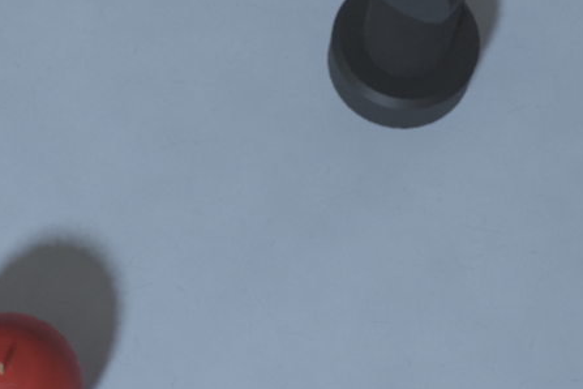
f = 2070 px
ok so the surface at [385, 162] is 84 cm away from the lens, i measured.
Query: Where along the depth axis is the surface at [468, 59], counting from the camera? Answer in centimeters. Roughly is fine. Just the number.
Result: 83
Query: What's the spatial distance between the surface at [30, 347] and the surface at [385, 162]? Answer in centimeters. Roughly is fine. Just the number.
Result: 17
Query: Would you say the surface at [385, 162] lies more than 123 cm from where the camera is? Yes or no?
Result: No.
